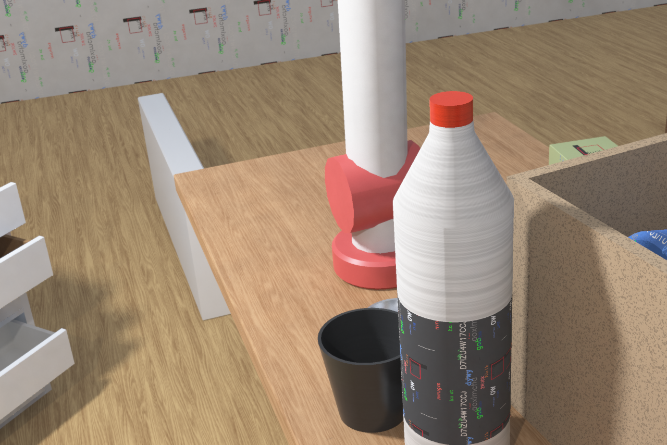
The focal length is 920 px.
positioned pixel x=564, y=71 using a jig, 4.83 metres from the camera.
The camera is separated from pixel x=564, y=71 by 4.83 metres.
